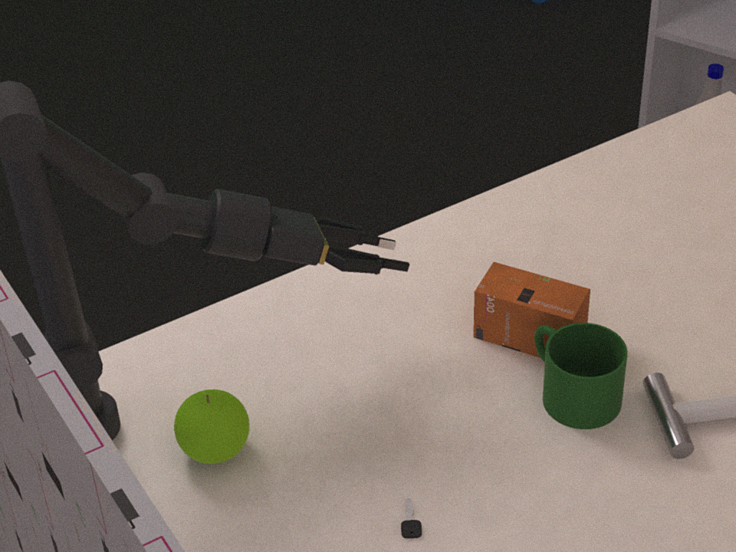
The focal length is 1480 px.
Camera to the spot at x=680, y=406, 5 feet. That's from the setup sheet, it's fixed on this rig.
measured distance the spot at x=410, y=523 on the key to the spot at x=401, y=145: 7 feet
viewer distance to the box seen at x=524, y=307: 5 feet
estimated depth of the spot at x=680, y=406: 5 feet
